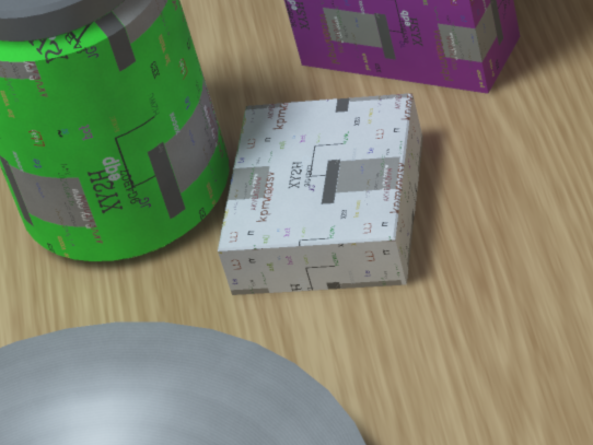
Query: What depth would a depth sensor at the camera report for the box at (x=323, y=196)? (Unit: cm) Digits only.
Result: 89.4
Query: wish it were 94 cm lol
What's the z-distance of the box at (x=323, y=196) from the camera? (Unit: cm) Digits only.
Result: 89.4
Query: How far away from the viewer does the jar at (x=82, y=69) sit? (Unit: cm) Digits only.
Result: 85.5
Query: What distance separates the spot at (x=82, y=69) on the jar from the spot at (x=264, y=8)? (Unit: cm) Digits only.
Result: 18.9
